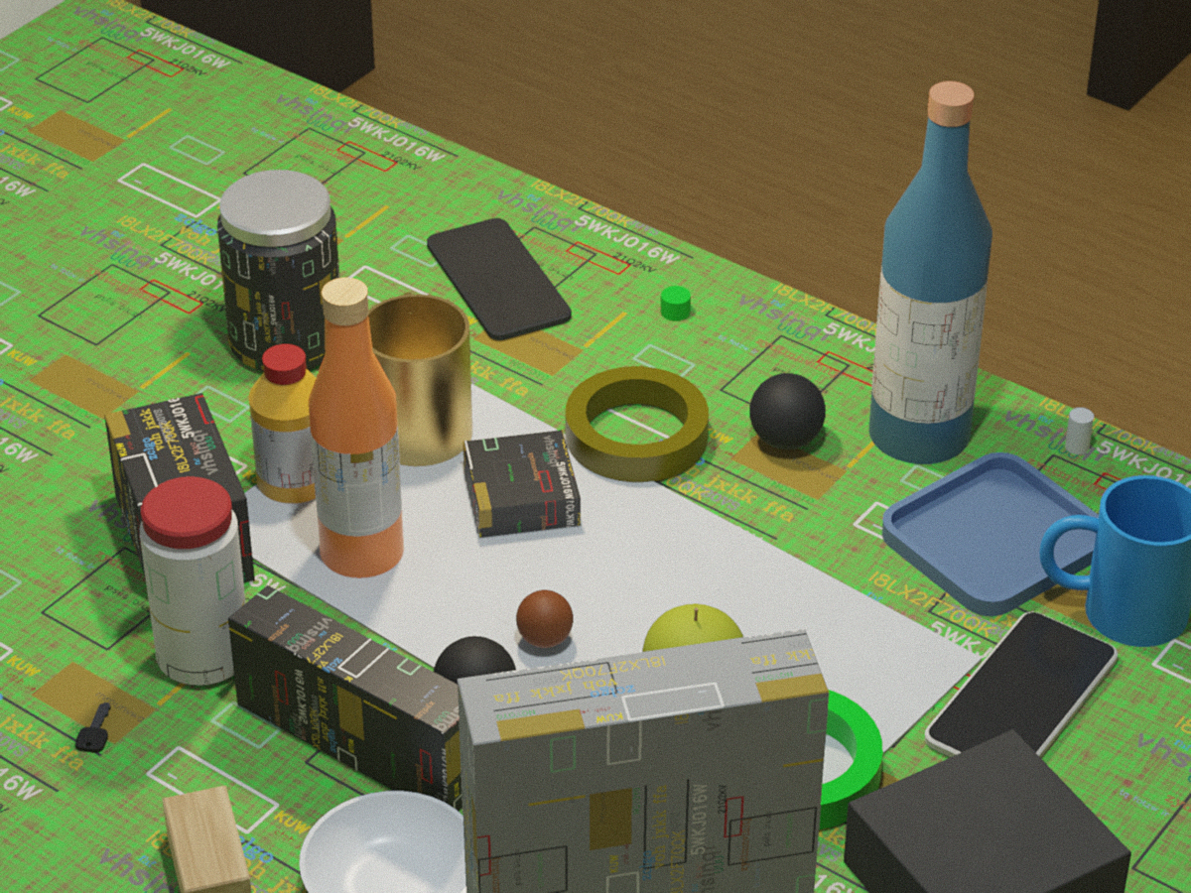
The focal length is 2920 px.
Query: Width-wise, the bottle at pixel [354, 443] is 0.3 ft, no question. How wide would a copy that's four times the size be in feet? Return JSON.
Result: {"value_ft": 1.2}
